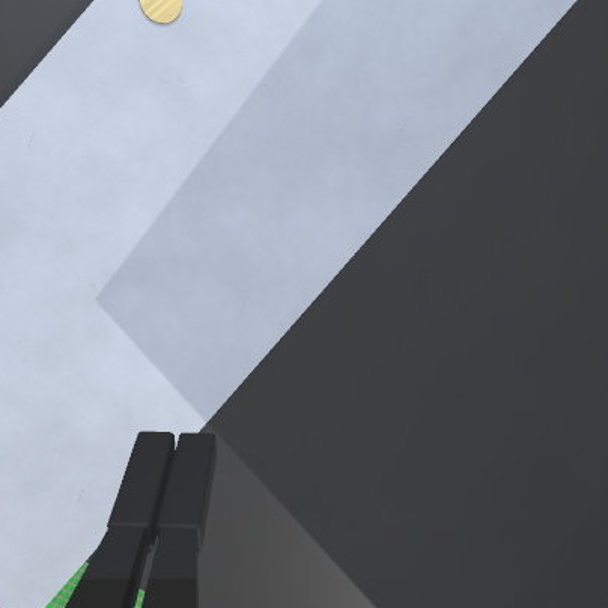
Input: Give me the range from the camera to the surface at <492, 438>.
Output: 442 mm
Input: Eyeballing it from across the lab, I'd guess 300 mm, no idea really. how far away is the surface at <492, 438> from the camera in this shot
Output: 442 mm
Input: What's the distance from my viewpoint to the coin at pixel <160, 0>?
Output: 312 mm
